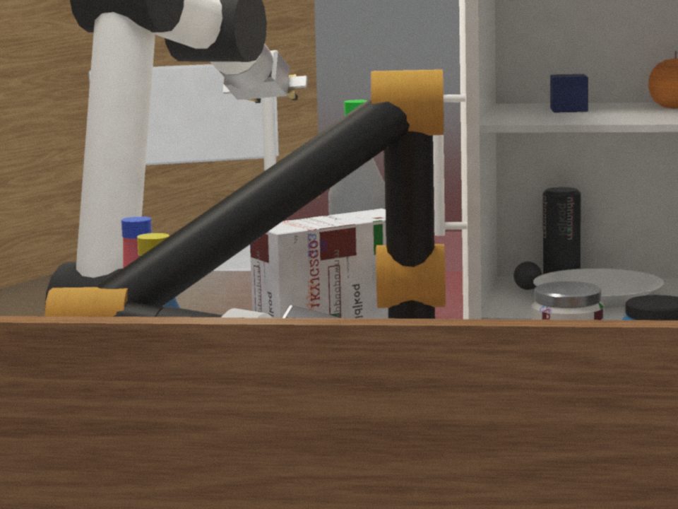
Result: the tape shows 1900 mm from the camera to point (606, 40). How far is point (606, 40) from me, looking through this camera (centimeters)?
190
